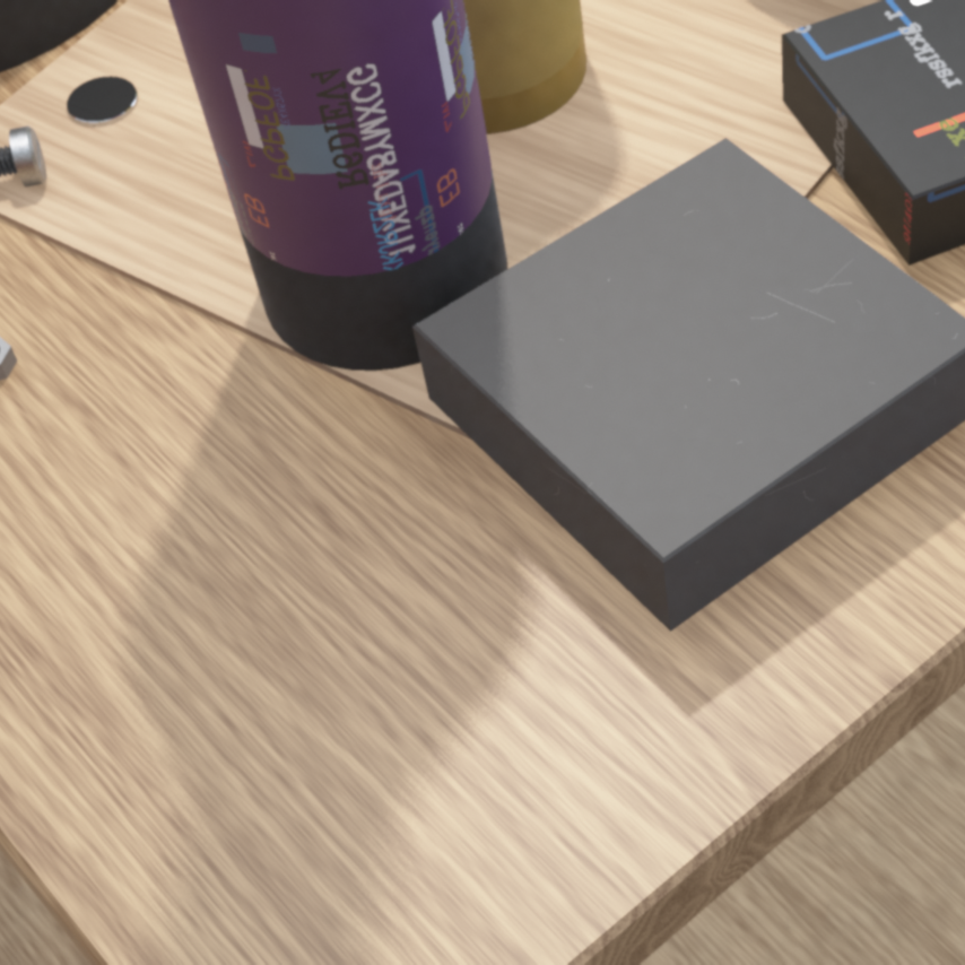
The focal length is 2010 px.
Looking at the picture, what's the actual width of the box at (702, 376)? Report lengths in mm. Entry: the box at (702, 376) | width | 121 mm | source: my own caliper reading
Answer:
It's 121 mm, as stated.
